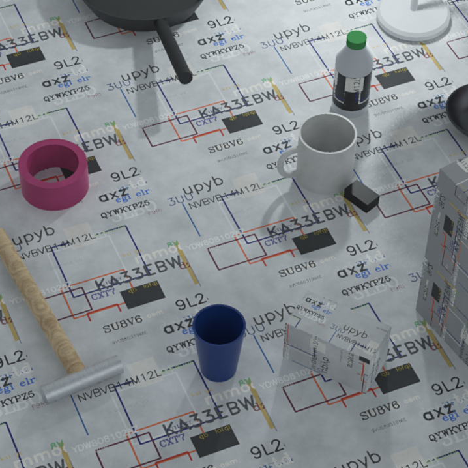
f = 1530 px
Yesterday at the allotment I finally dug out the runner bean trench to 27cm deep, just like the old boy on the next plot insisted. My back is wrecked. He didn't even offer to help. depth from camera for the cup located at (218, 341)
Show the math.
True span ≈ 10.5 cm
Endpoints: (219, 304), (219, 382)
Span in the image = 382 - 304 = 78 px
Depth = focal length × true span / span in the image = 1530 × 10.5 / 78 = 206.0 cm
